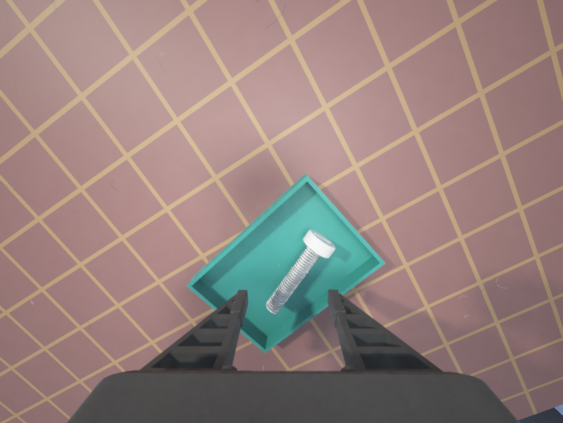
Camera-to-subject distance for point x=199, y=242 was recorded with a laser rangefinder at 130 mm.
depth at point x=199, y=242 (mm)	130
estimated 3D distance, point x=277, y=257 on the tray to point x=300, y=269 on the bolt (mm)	18
